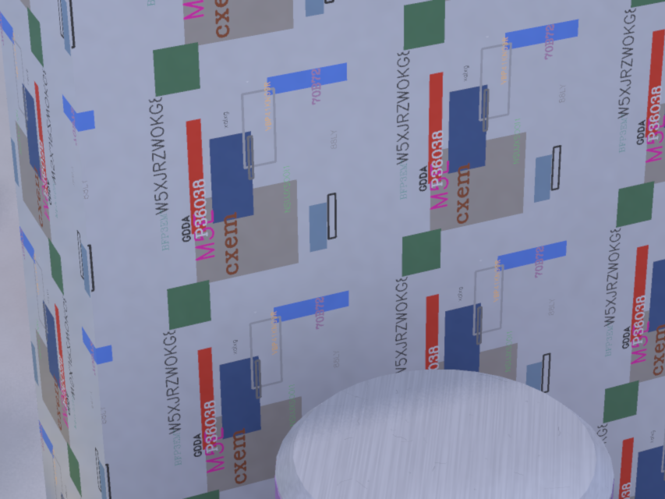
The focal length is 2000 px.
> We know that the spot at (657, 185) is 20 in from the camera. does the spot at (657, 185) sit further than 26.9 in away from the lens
nope
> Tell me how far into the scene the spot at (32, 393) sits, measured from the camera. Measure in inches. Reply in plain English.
25.9 in from the camera.
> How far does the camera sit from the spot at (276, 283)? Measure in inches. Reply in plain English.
That's 18.7 in.
